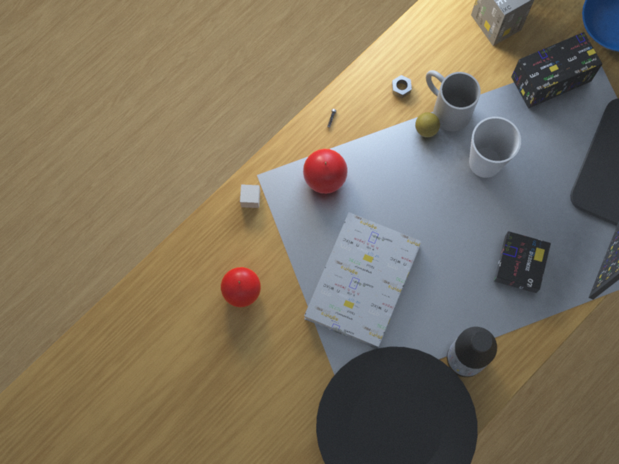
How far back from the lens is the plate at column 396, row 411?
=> 1.67 m
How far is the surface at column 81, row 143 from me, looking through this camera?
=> 2.62 m
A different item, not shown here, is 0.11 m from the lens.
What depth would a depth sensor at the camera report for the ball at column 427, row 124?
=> 1.76 m
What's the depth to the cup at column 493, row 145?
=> 1.77 m
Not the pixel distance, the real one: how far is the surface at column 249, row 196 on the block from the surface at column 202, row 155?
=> 0.89 m
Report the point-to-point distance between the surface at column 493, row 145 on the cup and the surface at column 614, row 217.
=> 0.24 m
